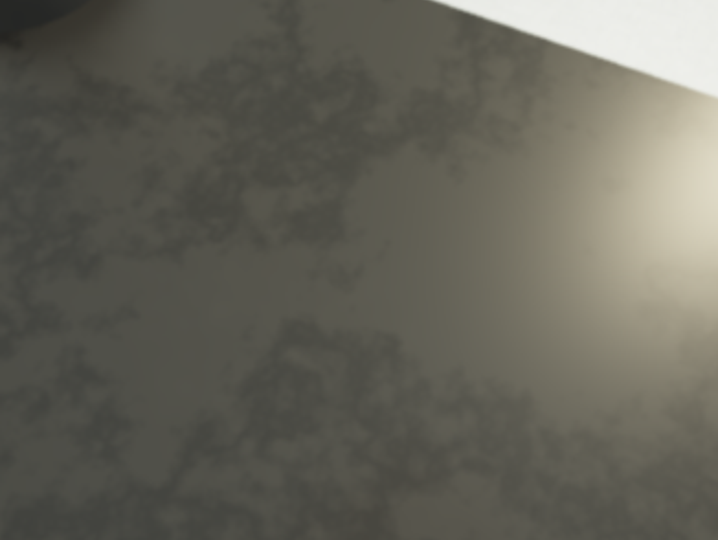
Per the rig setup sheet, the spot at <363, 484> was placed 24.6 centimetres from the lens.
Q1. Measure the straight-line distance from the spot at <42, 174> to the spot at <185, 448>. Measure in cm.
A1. 17.2 centimetres

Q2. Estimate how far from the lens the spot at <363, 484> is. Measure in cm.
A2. 24.6 centimetres

